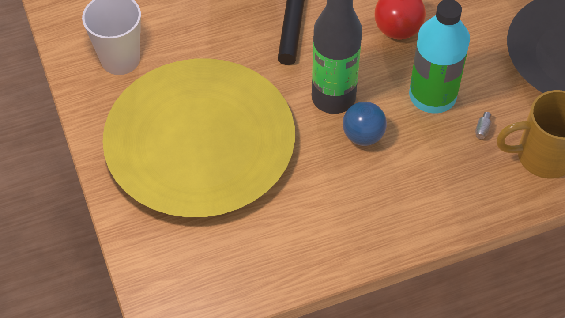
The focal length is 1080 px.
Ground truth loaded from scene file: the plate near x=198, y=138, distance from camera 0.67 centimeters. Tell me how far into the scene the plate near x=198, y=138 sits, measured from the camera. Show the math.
0.67 centimeters can't be right, so I'll go by the picture.
Real size: about 24.6 cm
Endpoints: (103, 137), (294, 137)
Apparent size = 294 - 103 = 191 px
Distance = focal length * real size / apparent size = 1080 * 24.6 / 191 = 139.1 cm
